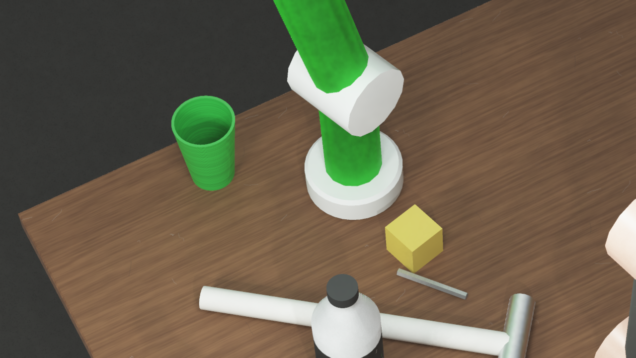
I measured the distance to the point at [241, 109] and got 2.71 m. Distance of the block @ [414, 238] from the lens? 1.76 m
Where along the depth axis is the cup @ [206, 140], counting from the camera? 1.85 m
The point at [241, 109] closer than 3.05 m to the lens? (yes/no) yes
